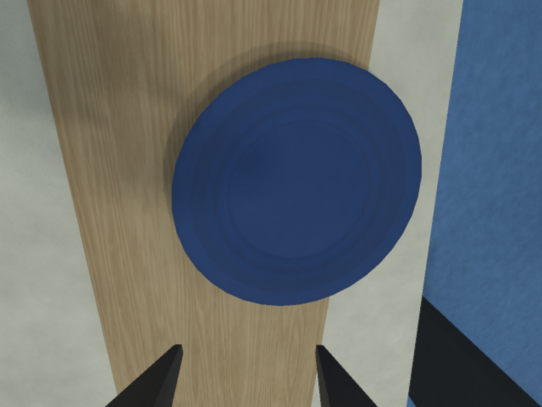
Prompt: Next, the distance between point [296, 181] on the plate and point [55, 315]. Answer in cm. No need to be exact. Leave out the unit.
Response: 26

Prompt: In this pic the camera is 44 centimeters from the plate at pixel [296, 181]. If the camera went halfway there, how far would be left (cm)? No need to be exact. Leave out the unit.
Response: 22

